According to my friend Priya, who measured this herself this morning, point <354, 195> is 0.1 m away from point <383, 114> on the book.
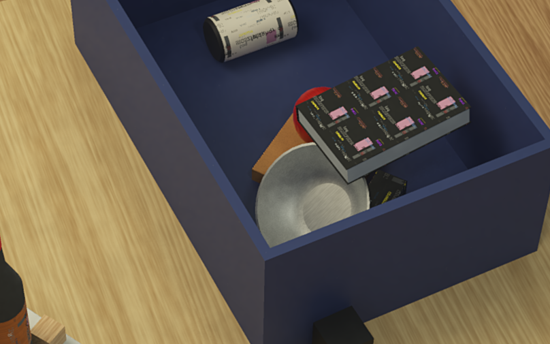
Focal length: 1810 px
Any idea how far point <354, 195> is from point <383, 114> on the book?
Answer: 0.1 m
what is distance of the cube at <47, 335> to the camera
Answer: 1.78 m
